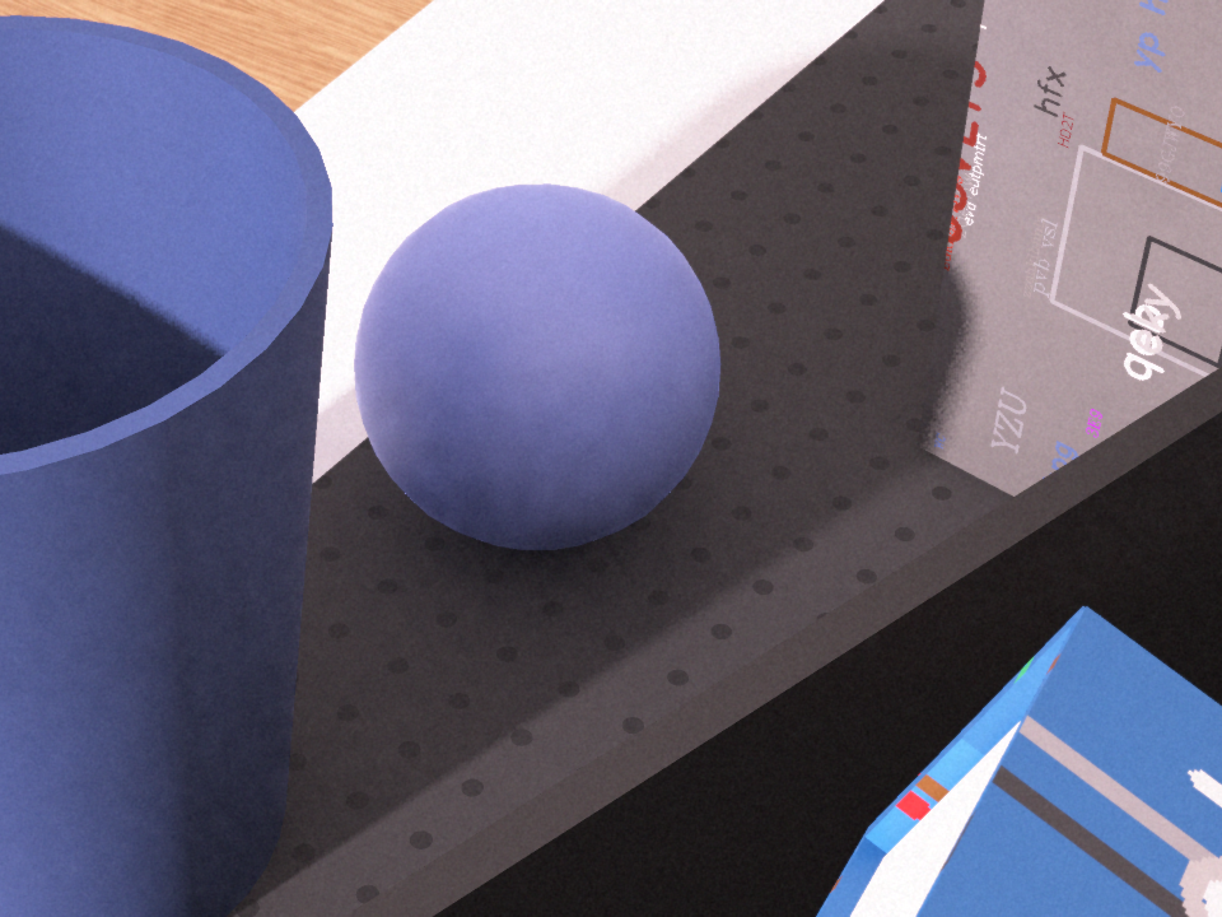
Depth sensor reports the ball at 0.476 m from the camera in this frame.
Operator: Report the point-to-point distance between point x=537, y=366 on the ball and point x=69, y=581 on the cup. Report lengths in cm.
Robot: ~14.2 cm.
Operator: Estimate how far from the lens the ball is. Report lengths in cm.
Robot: 47.6 cm.
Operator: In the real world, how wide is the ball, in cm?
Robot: ~7.6 cm.
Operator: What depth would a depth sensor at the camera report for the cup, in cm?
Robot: ~35.8 cm.
